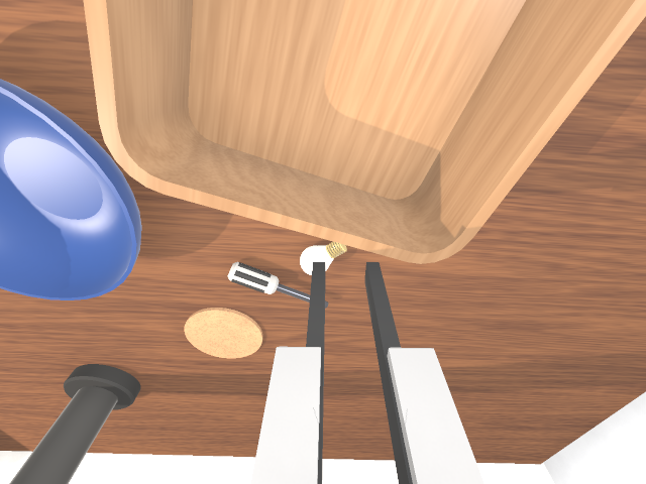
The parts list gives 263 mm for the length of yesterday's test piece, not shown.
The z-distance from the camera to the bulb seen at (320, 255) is 232 mm.
